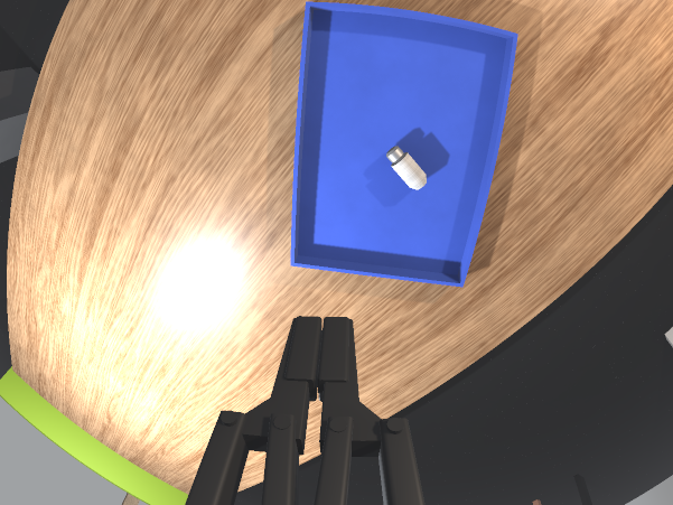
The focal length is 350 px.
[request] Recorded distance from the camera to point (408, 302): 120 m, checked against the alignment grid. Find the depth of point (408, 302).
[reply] Roughly 0.476 m. The 120 m figure must have the wrong number or unit.
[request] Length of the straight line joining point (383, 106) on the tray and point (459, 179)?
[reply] 0.121 m
